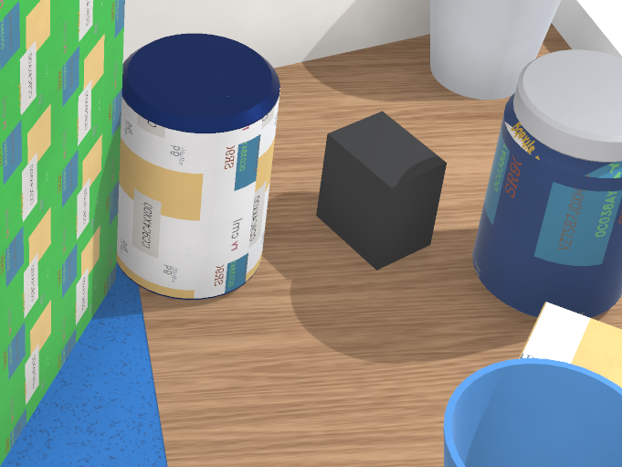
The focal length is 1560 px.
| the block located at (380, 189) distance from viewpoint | 749 mm |
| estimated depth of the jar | 699 mm |
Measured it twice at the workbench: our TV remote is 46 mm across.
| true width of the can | 70 mm |
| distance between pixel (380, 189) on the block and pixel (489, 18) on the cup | 151 mm |
